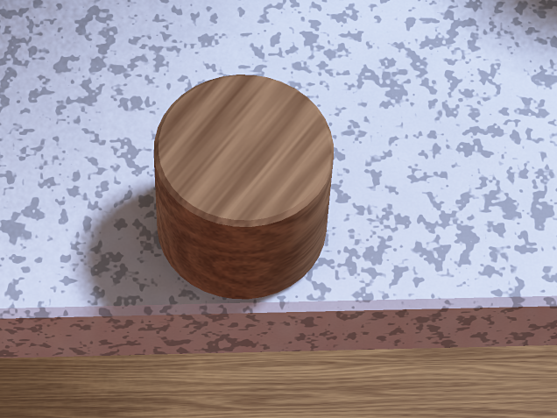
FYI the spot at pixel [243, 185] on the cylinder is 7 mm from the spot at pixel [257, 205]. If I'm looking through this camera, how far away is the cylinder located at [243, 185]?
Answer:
525 mm.
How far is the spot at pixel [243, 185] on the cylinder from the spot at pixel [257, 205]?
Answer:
7 mm.
